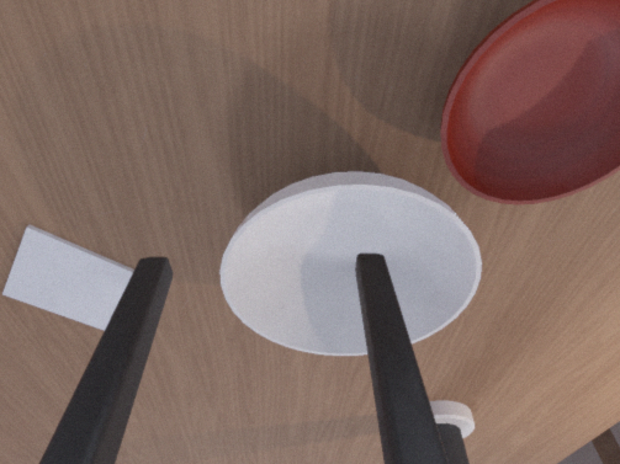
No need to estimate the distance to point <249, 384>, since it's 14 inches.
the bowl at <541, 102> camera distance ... 6.7 inches
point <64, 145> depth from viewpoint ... 7.5 inches
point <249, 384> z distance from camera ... 14 inches
